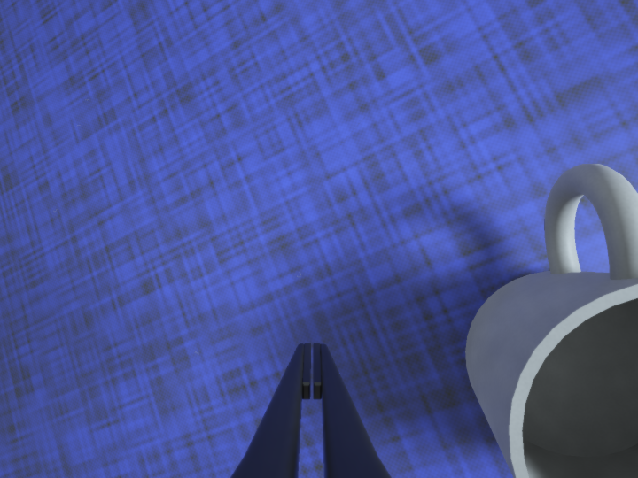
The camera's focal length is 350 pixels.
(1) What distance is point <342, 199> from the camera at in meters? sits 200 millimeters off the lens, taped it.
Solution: 0.2 m
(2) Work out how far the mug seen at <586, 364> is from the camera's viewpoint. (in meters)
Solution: 0.16 m
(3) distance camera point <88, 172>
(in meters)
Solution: 0.251 m
